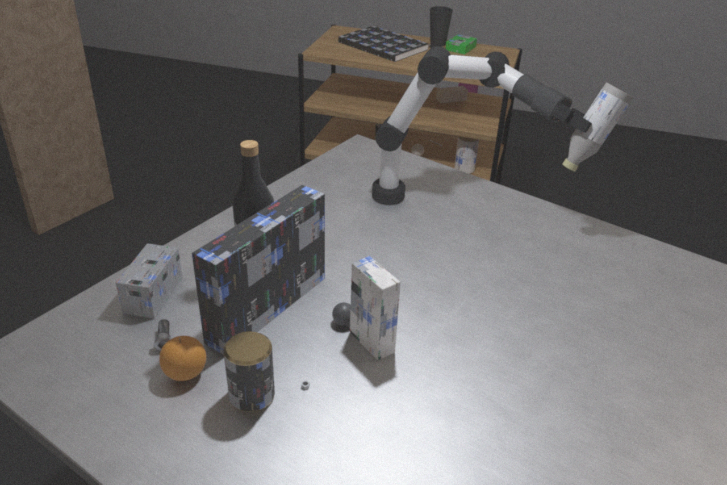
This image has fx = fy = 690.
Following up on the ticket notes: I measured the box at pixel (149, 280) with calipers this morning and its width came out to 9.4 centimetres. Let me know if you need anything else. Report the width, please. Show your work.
True size = 9.4 cm, as given
So the width is 9.4 cm.
